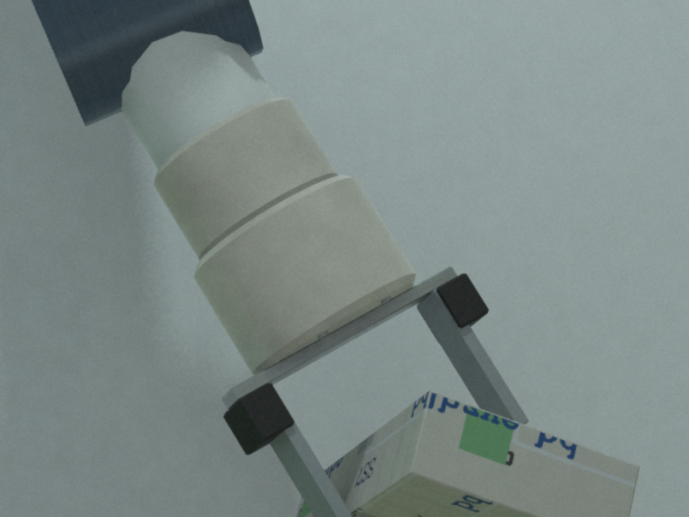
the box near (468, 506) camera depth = 86.5 cm
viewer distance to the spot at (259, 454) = 107.9 cm
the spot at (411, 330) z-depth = 109.3 cm
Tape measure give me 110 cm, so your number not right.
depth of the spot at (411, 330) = 110 cm
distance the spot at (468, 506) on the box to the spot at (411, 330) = 23.8 cm
